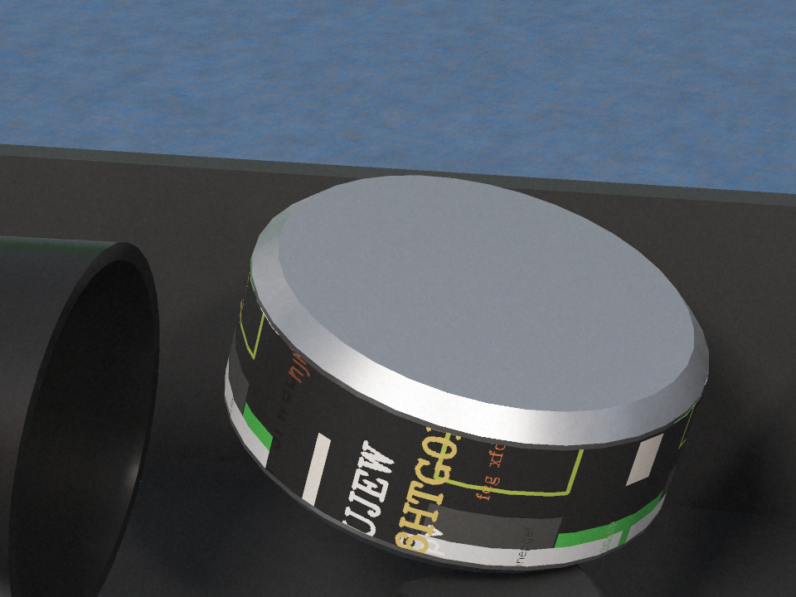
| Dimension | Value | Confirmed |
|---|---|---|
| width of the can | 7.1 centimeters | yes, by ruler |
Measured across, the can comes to 7.1 centimeters.
